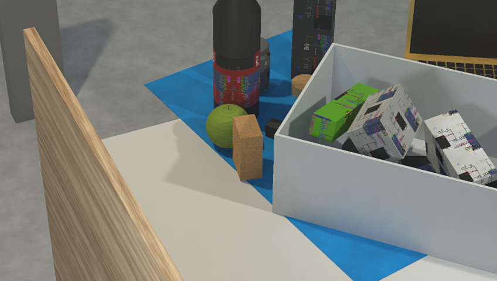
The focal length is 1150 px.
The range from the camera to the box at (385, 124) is 6.1 feet.
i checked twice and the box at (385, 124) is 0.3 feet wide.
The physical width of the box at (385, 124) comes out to 0.3 feet.
